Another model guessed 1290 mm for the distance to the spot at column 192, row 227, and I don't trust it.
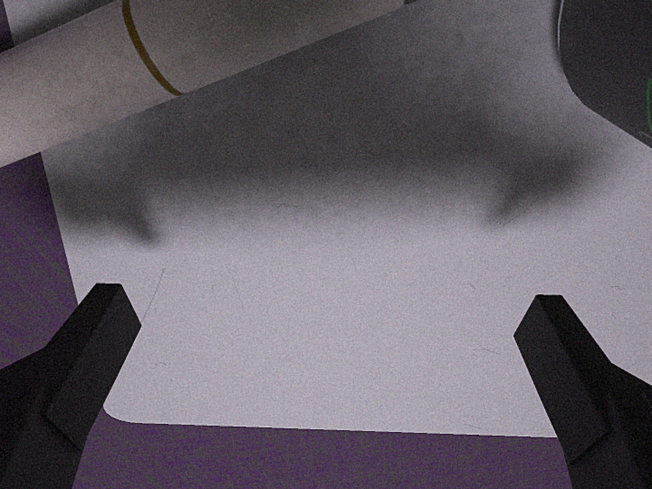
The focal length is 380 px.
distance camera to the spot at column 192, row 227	117 mm
